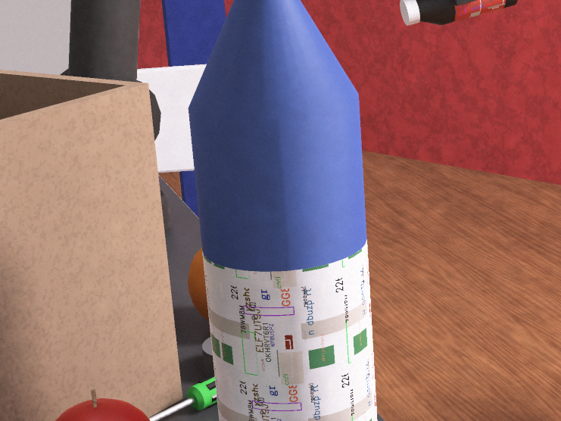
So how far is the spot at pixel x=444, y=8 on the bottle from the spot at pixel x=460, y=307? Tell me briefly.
Approximately 81 inches.

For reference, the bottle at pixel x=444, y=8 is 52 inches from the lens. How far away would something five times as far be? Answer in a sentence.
That would be 260 inches.

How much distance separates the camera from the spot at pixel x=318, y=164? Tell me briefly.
23 inches from the camera.

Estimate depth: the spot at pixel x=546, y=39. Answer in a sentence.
That's 165 inches.

